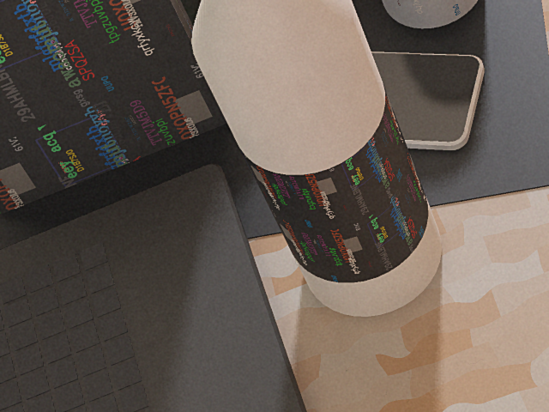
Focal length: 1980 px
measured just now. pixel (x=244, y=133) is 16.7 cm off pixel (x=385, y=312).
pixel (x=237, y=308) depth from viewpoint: 107.5 cm
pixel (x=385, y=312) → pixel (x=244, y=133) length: 16.7 cm
